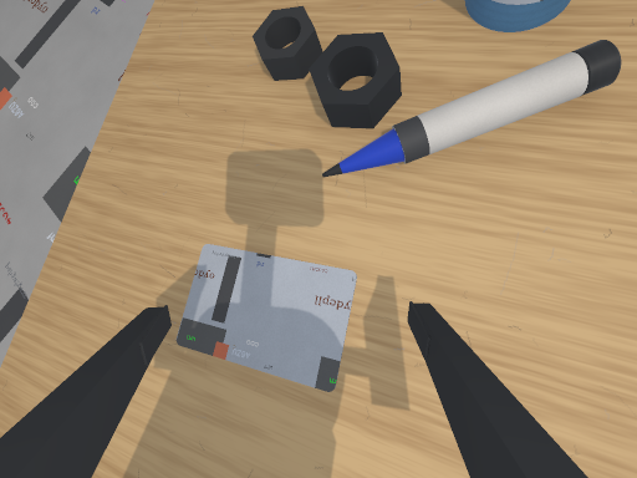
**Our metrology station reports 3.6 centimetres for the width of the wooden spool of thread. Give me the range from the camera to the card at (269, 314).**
approximately 15.9 centimetres

